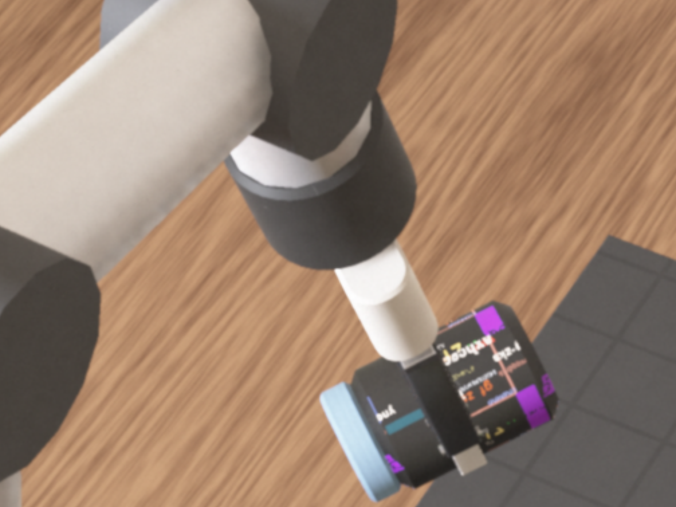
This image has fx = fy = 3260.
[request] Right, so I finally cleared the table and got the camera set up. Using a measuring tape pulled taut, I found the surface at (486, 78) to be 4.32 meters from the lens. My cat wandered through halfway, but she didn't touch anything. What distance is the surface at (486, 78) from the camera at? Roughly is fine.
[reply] 4.32 meters
